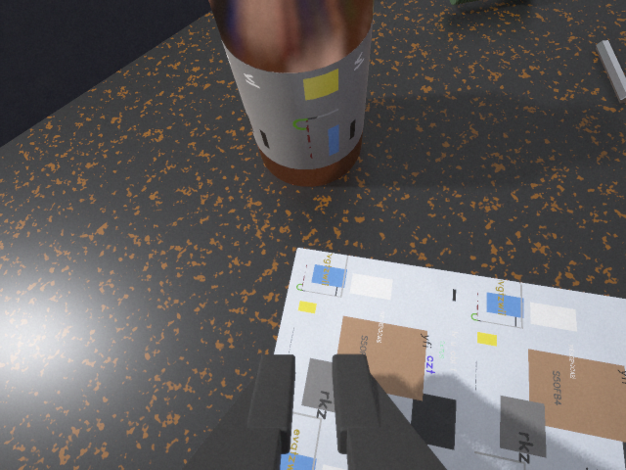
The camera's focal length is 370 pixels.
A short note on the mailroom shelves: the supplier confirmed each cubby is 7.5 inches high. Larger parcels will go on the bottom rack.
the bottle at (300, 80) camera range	4.5 inches.
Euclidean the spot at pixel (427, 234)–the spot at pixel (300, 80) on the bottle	3.4 inches.
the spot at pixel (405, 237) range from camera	6.4 inches.
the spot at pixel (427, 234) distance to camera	6.4 inches.
